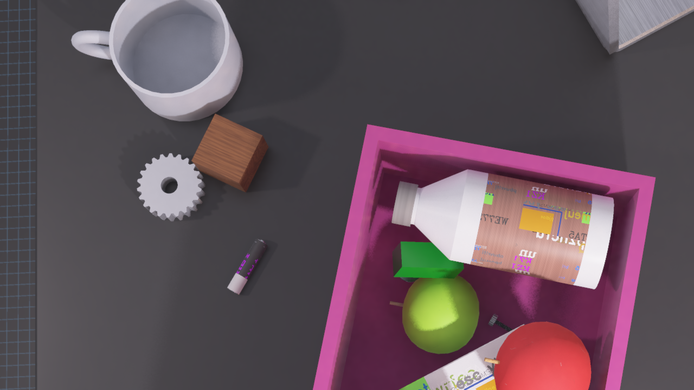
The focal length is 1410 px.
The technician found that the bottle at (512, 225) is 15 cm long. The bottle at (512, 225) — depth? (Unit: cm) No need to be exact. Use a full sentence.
The distance from the camera to the bottle at (512, 225) is 97 cm.
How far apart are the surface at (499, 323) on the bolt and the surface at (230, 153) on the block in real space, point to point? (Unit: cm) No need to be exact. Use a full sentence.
The segment joining the surface at (499, 323) on the bolt and the surface at (230, 153) on the block has a length of 24 cm.
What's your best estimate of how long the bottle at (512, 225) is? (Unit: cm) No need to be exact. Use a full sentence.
Along its longest axis, the bottle at (512, 225) measures 15 cm.
